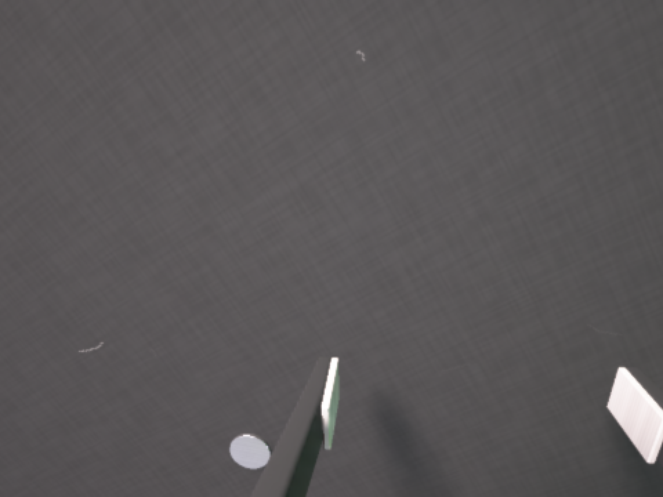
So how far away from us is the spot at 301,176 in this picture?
15.7 cm.

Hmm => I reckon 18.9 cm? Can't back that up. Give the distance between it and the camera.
15.7 cm.

